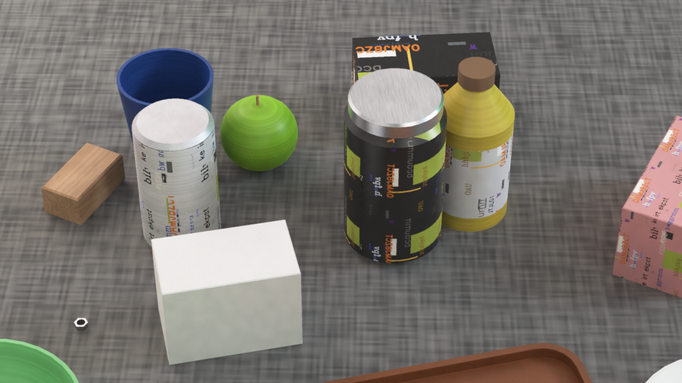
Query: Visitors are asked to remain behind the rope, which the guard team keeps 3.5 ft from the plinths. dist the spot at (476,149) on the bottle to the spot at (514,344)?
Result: Close to 0.5 ft.
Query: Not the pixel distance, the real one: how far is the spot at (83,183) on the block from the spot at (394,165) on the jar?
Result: Estimated: 0.9 ft.
